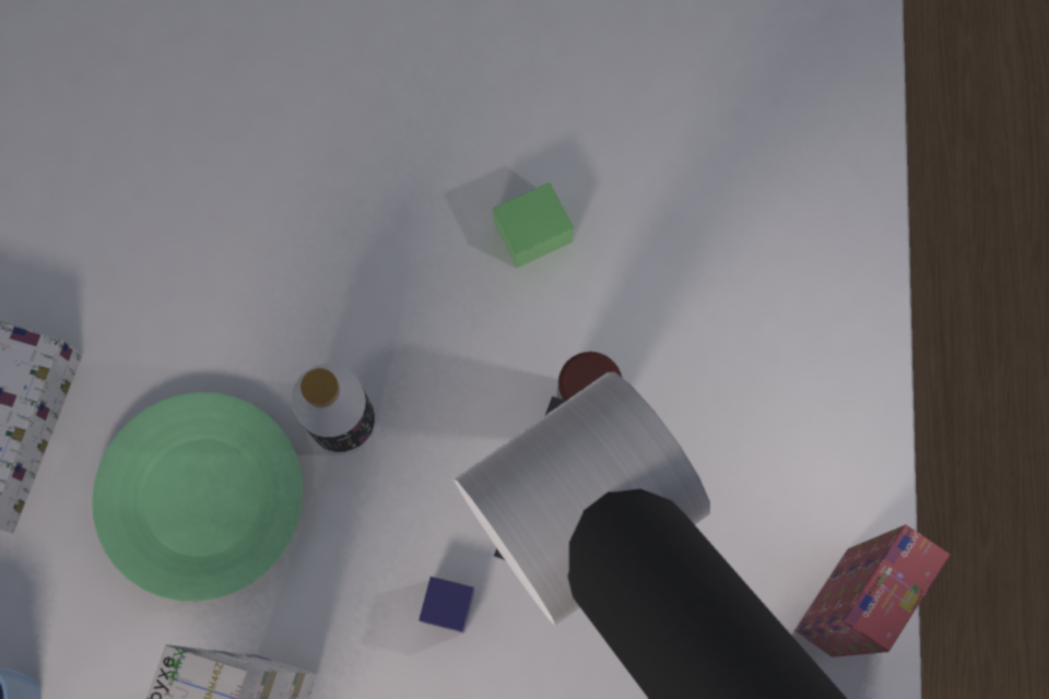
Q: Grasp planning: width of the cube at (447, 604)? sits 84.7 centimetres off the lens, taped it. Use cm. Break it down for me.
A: Depth ≈ 84.7 cm, as given
Edge pixels: (424, 598), (469, 610)
Size in pixels = √((469 - 424)² + (610 - 598)²) = 47 px
Focal length ≈ 1340 px
Real size = depth · size in pixels / focal length = 84.7 · 47 / 1340 = 3.0 cm
